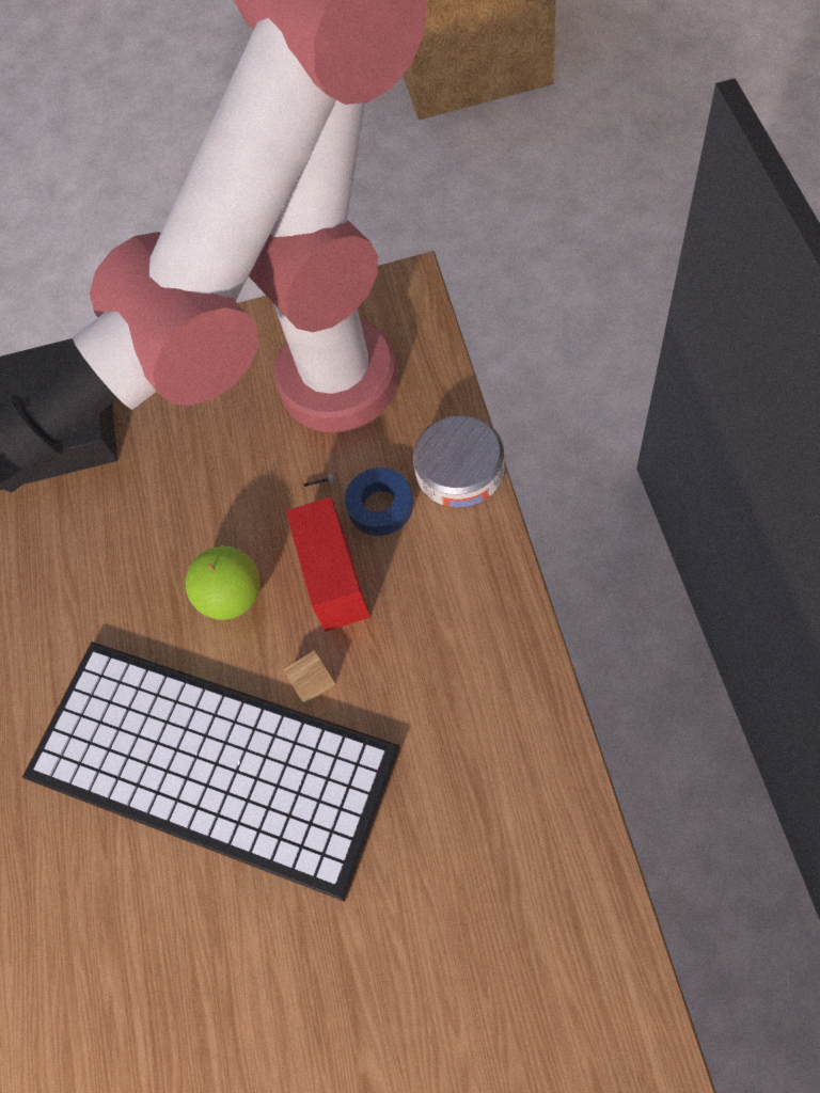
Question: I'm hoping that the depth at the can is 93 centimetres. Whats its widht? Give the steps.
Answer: Distance from the camera ≈ 89.0 cm
Edge pixels: (413, 461), (504, 461)
Size in the image = 504 - 413 = 91 px
Focal length ≈ 960 px
Physical size = distance from the camera · size in the image / focal length = 89.0 · 91 / 960 = 8.4 cm
